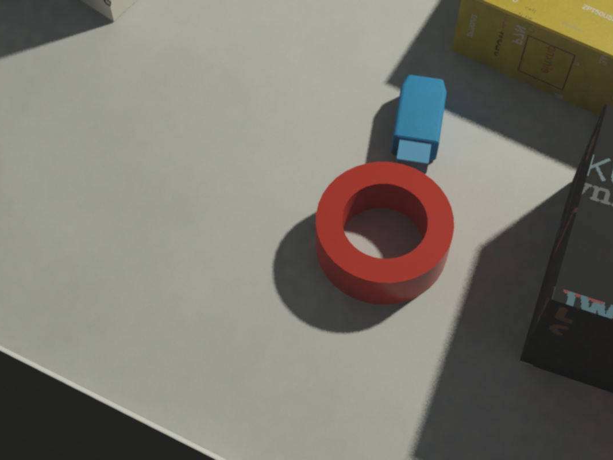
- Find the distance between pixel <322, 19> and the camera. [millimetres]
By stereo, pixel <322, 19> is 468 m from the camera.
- 468 m can't be right. It looks like about 468 mm.
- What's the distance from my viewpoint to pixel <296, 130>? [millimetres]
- ~441 mm
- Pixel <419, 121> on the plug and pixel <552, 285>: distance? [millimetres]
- ~103 mm
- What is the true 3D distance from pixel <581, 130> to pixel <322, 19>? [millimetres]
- ~121 mm
